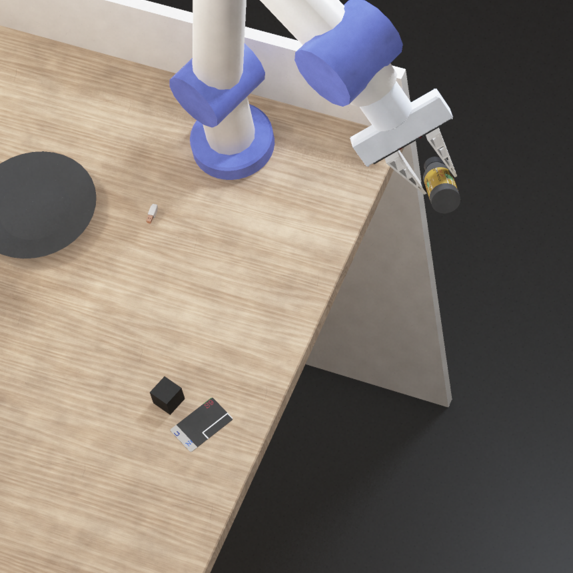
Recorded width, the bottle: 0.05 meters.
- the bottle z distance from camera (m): 4.45
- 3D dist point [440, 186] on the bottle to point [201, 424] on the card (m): 0.67
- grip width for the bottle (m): 0.05
